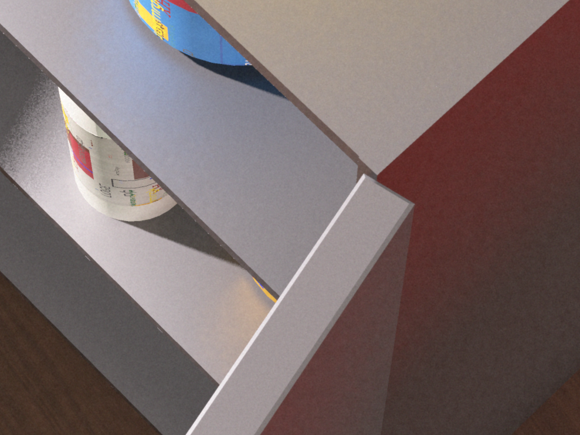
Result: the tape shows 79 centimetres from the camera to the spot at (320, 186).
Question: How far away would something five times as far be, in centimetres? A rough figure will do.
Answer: 395

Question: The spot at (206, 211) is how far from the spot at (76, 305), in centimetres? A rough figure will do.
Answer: 32

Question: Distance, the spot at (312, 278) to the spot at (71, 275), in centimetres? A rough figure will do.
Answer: 50

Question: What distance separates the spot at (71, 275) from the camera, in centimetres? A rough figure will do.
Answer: 110

